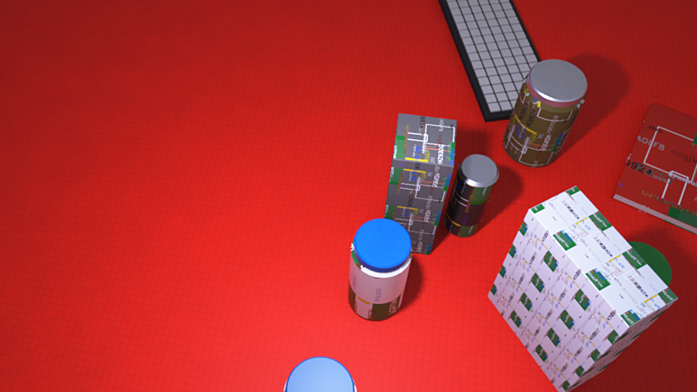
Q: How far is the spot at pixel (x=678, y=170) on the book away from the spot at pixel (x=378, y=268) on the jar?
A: Approximately 21.4 inches
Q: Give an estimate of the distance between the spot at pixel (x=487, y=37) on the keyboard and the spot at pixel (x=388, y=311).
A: Approximately 21.9 inches
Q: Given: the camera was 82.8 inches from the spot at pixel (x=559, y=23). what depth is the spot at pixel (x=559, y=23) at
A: 82.8 inches
